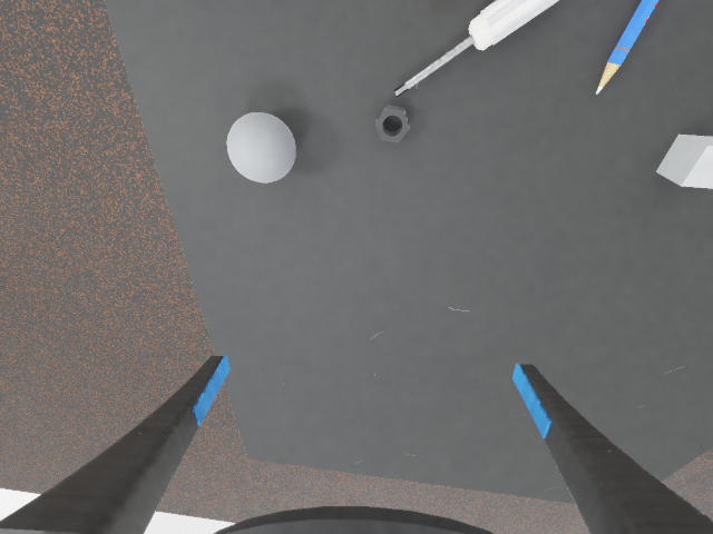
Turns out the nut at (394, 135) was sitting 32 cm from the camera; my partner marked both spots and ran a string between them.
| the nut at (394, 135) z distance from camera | 32 cm |
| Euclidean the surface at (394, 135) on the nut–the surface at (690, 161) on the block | 26 cm |
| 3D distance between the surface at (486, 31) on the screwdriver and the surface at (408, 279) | 27 cm |
